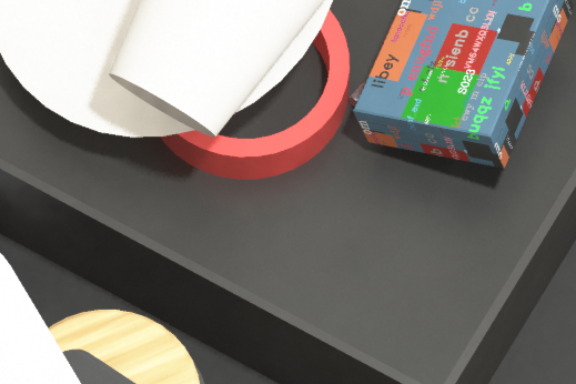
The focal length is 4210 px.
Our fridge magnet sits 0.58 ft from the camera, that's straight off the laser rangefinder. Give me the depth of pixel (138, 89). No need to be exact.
6 ft, roughly.
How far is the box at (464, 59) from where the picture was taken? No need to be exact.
It's about 6 ft away.
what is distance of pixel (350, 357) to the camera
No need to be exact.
I'd say 6 ft.
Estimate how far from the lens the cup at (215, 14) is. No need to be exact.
Its depth is about 6 ft.
